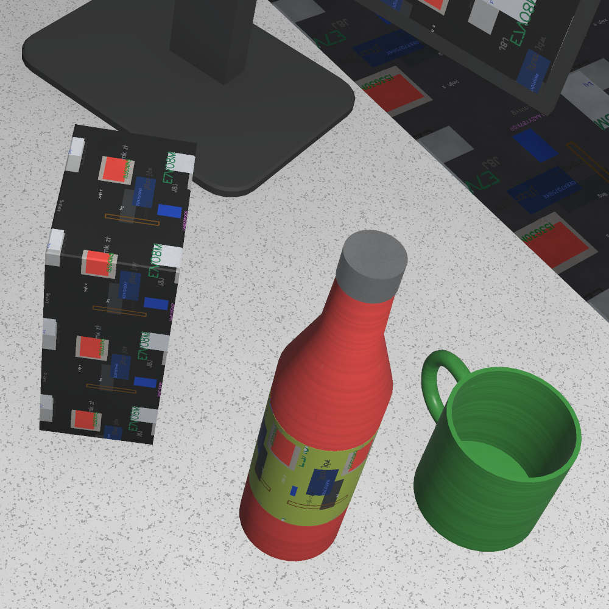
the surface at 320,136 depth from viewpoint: 95.7 centimetres
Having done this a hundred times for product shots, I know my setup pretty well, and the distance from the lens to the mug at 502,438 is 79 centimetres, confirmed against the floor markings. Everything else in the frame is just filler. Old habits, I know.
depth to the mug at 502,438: 79 centimetres
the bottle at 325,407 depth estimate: 61.7 centimetres
